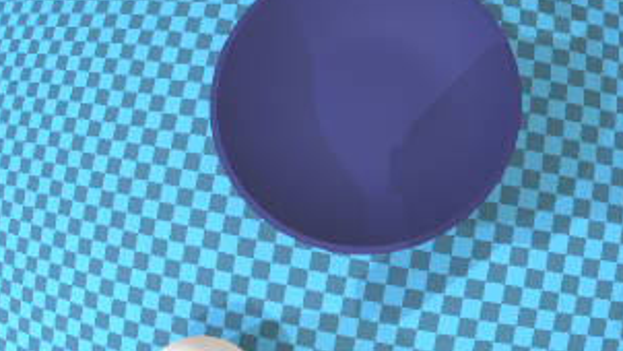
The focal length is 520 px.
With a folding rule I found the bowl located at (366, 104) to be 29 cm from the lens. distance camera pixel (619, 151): about 26.6 cm
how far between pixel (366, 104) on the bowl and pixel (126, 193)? about 15.7 cm
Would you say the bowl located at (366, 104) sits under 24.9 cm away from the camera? no
